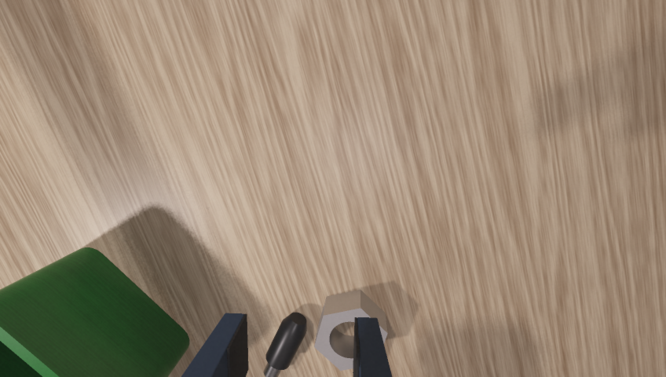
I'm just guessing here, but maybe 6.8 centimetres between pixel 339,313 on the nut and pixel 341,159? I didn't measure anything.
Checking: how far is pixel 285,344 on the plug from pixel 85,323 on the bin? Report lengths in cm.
10.9
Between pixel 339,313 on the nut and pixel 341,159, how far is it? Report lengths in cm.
8.8
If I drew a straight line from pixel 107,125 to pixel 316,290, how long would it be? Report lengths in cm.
16
